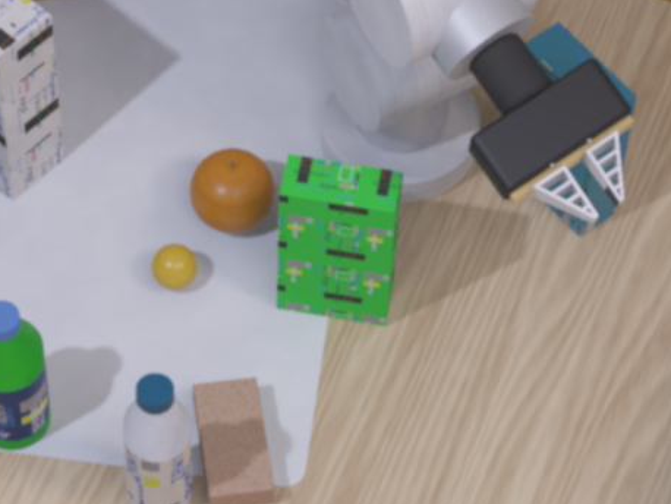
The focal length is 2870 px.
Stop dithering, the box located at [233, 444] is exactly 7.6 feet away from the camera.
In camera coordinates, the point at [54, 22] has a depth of 8.5 feet.
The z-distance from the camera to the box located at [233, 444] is 7.6 feet.
